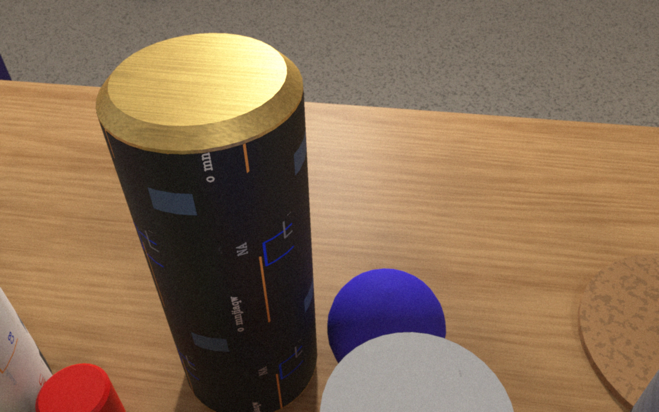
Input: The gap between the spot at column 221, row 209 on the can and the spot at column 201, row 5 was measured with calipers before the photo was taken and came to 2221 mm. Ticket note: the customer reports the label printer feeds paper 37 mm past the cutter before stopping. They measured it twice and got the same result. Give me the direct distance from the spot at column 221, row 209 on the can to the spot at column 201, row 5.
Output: 2221 mm
